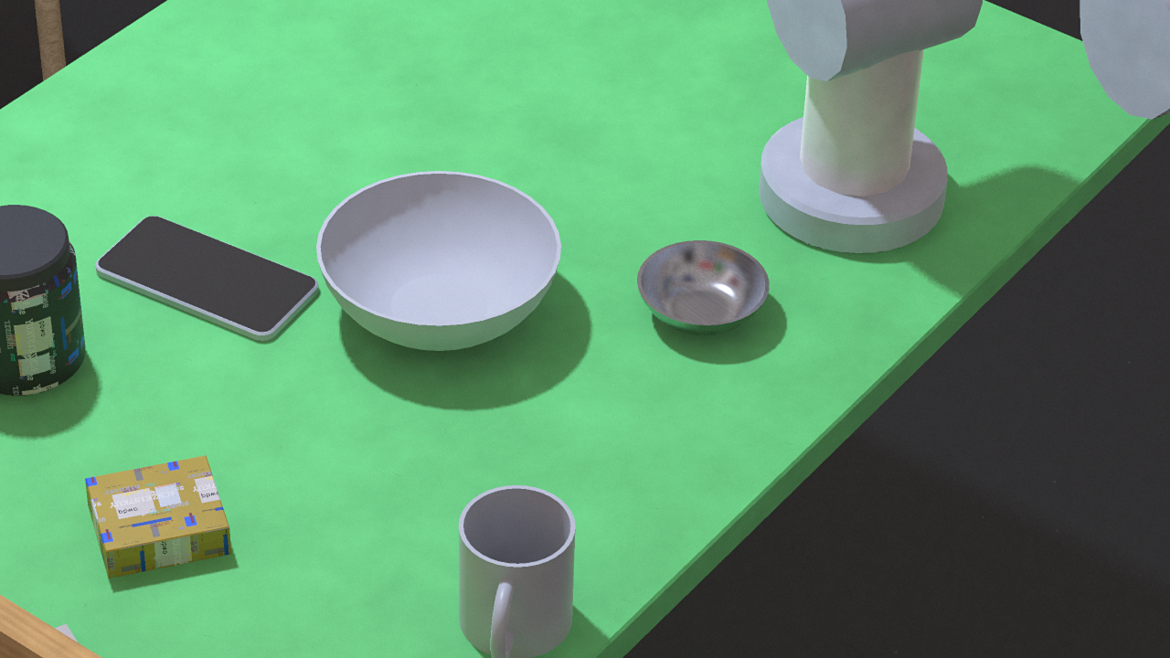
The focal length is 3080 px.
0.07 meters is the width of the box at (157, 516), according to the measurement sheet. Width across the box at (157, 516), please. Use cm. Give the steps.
Actual size ≈ 7.0 cm (as stated)
There's nothing to calculate: the width is 7.0 cm.
